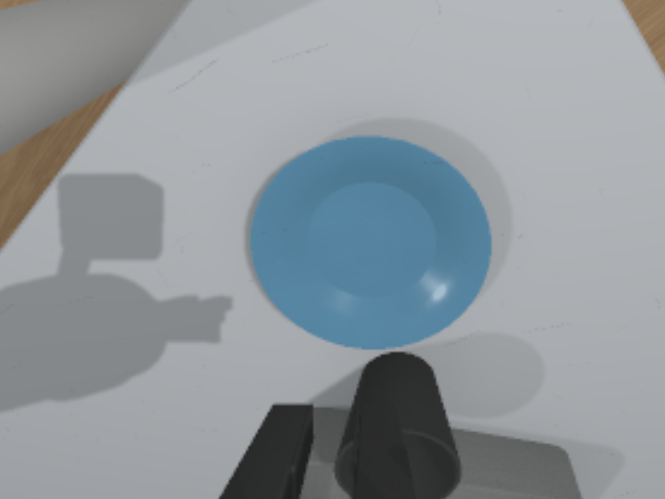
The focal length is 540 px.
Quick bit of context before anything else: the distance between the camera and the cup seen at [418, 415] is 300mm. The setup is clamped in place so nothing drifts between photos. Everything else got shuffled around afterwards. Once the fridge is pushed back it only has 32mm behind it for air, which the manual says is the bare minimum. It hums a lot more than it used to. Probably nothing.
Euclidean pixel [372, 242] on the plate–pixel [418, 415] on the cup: 104mm.
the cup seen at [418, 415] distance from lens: 300mm.
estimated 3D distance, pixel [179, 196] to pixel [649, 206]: 264mm.
